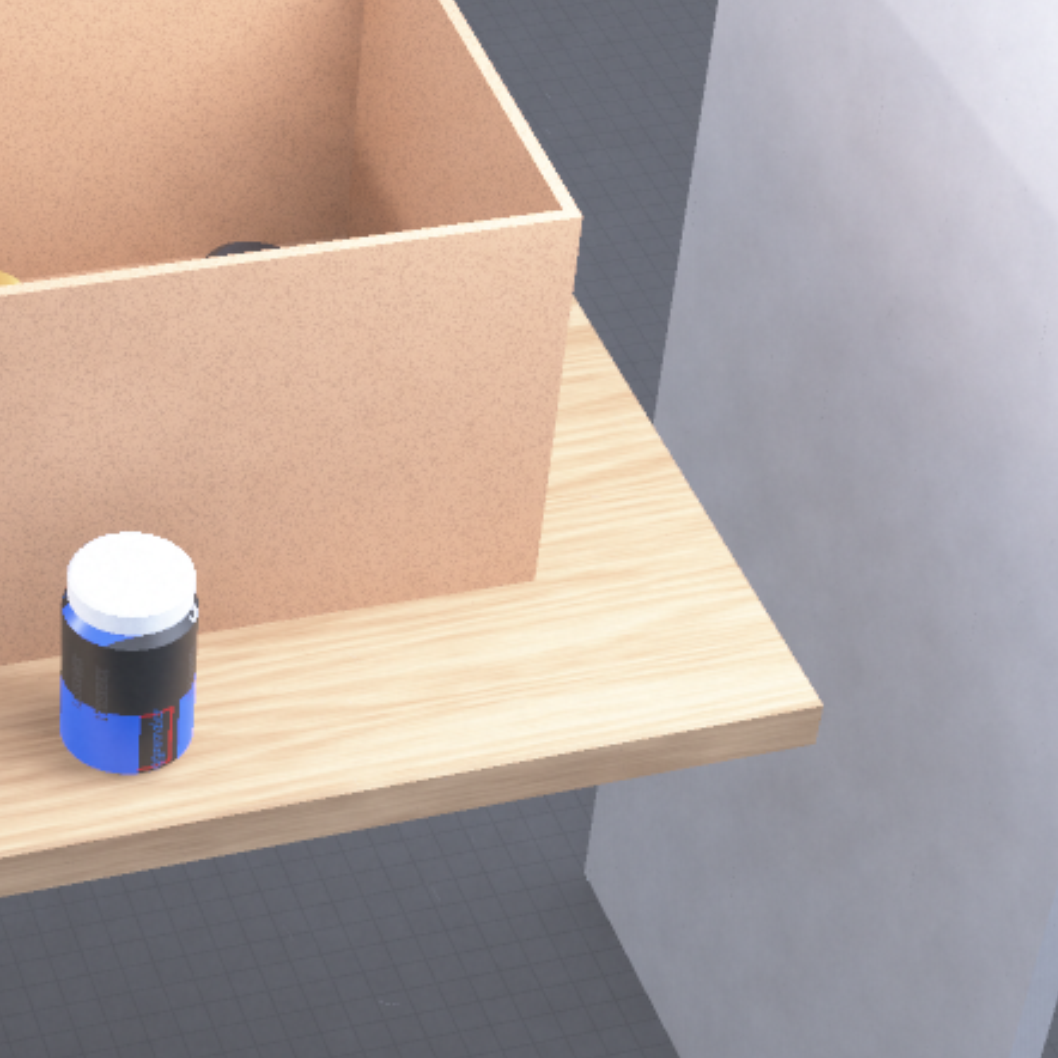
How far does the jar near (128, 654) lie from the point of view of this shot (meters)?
1.64 meters
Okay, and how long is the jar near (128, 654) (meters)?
0.11 meters
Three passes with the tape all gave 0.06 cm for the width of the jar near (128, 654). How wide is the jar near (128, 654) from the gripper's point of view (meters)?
I think there's been a mix-up: it looks like 0.06 meters, not 0.06 cm.
